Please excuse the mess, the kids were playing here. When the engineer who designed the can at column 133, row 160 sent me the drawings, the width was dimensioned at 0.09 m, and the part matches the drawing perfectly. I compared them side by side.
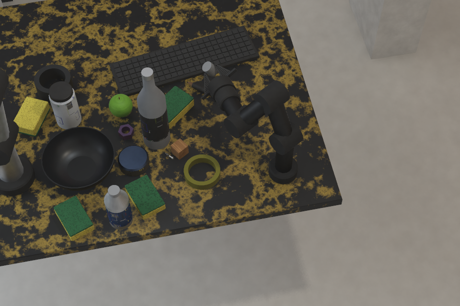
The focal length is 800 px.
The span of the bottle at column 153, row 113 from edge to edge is 0.08 m.
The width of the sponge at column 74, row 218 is 0.07 m.
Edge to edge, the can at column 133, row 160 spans 0.09 m.
